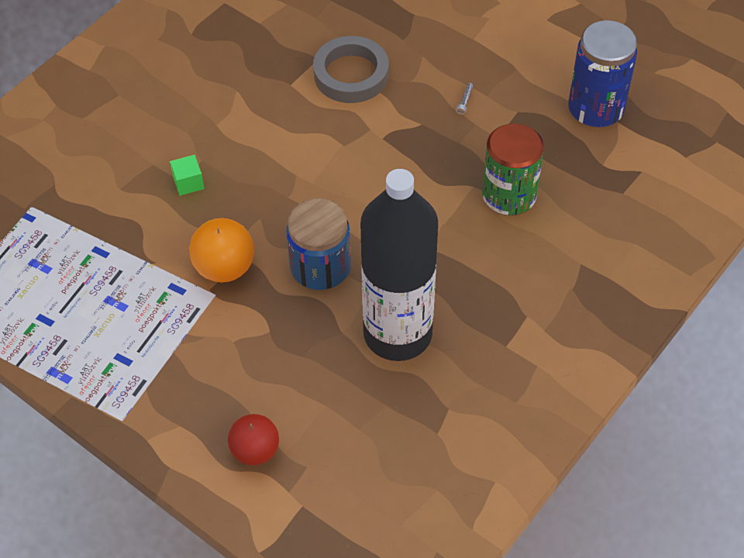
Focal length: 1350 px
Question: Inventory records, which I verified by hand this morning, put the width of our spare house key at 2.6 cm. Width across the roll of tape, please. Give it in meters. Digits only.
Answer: 0.11

